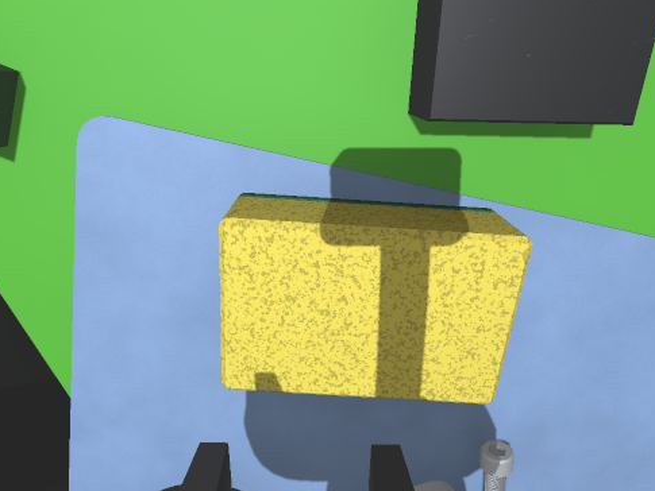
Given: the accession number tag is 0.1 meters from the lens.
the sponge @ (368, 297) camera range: 0.16 meters
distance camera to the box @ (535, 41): 0.14 meters
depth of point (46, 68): 0.18 meters
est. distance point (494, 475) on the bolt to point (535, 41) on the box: 0.19 meters
